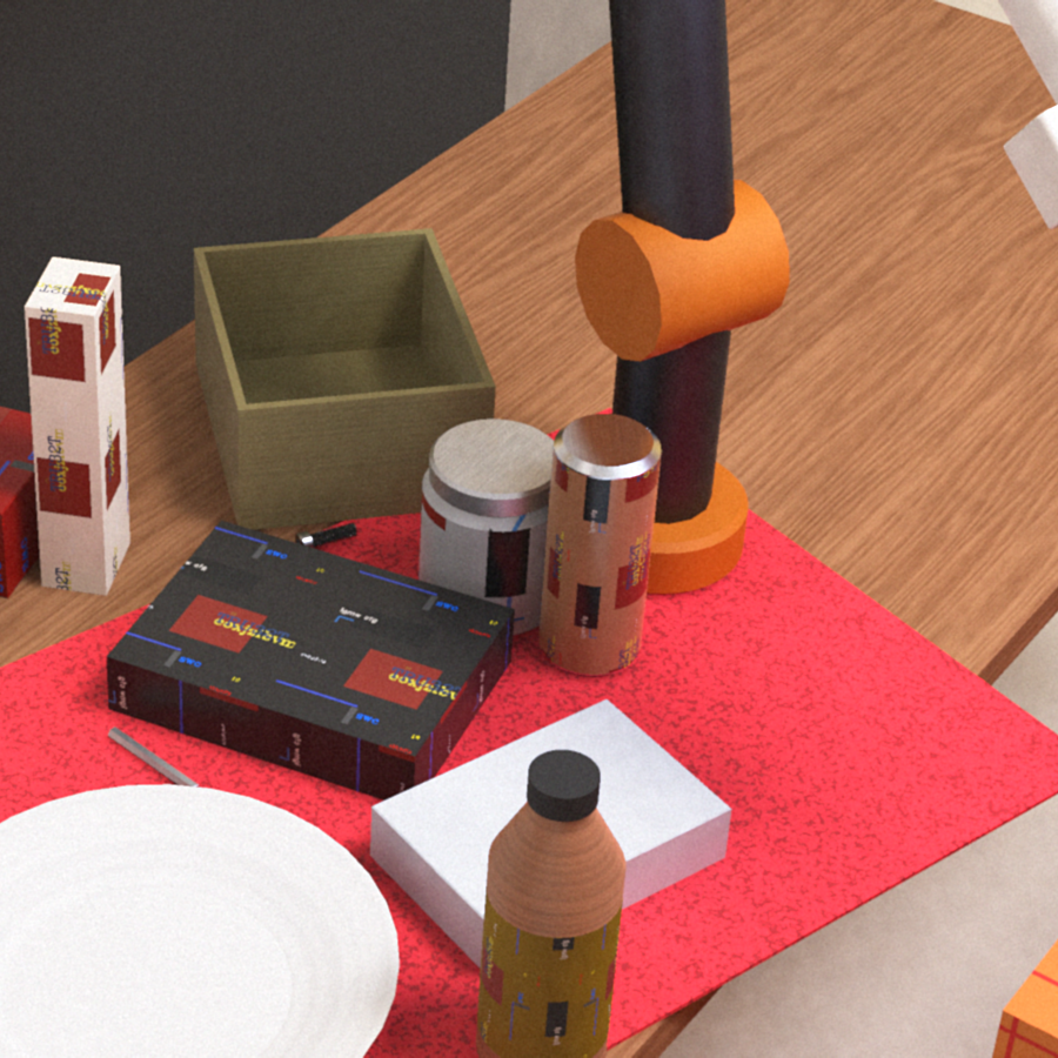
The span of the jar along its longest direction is 93 mm.
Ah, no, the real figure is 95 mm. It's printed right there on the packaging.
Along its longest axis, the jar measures 95 mm.
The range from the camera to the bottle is 1202 mm.
